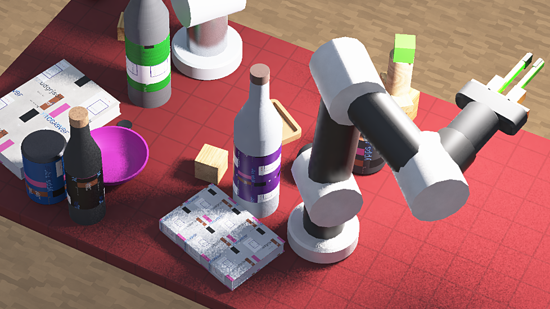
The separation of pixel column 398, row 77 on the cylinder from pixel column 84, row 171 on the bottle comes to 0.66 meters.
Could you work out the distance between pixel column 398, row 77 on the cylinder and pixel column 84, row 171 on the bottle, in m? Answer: Measured point to point, pixel column 398, row 77 on the cylinder and pixel column 84, row 171 on the bottle are 0.66 meters apart.
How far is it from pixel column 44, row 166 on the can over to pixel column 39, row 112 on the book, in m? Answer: Pixel column 44, row 166 on the can and pixel column 39, row 112 on the book are 0.24 meters apart.
